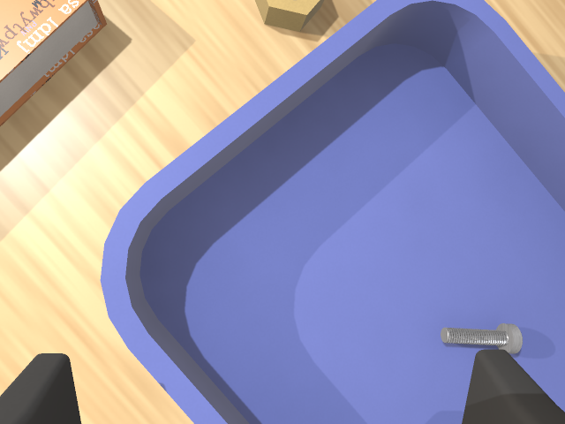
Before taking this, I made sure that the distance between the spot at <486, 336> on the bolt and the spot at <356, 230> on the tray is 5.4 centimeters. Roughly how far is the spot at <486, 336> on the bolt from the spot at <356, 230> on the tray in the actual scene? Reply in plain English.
It comes to 5.4 centimeters.
